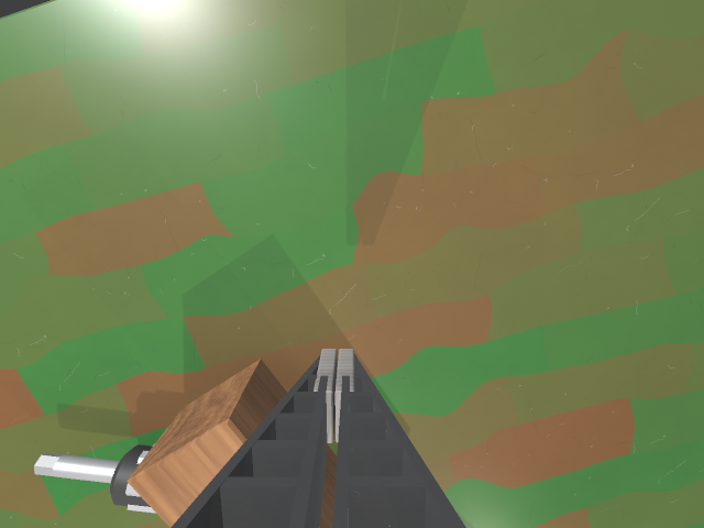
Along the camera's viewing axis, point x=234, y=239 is 6.6 inches out.
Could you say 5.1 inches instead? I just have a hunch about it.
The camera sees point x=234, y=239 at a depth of 6.6 inches.
